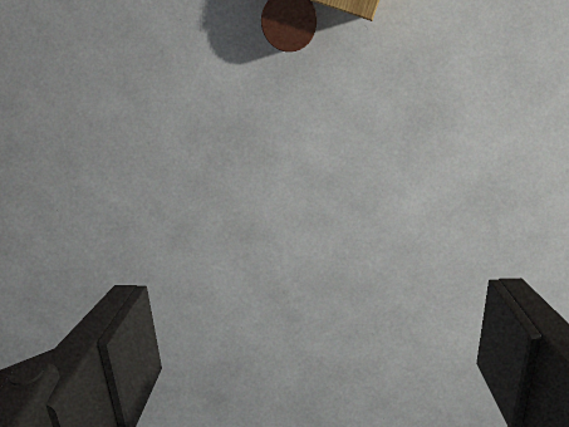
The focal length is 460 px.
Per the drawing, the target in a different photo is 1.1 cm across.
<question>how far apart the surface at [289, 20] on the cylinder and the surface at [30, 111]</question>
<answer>roughly 22.5 cm</answer>
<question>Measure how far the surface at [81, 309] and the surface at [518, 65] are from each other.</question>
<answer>Looks like 45.8 cm.</answer>
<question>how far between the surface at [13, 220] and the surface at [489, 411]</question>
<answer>They're about 53.5 cm apart.</answer>
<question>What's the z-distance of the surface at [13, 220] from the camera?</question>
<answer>44.1 cm or so.</answer>
